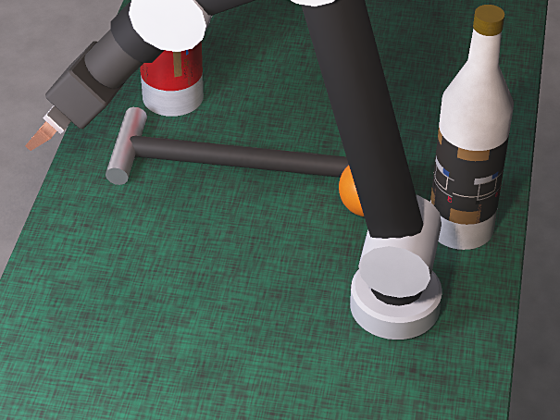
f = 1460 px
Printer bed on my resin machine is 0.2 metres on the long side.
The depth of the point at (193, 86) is 1.79 metres.
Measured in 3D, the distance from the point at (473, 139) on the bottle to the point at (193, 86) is 0.41 metres.
